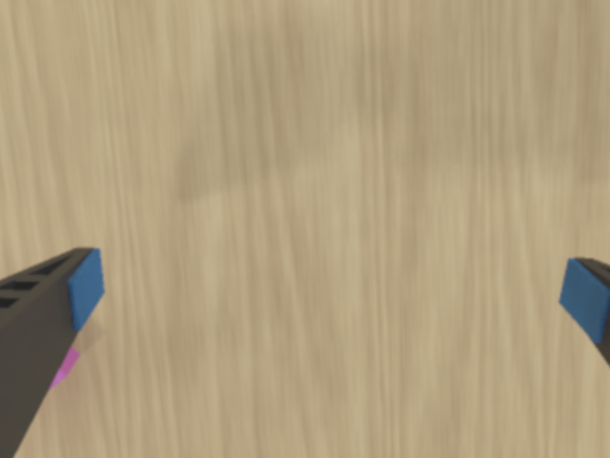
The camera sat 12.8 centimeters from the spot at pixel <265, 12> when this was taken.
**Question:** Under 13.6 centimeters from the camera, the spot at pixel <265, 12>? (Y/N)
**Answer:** Y

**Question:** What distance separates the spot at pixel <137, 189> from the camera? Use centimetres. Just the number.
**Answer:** 13.2

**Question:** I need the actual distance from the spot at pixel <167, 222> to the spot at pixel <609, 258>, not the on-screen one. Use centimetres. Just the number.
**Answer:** 11.8

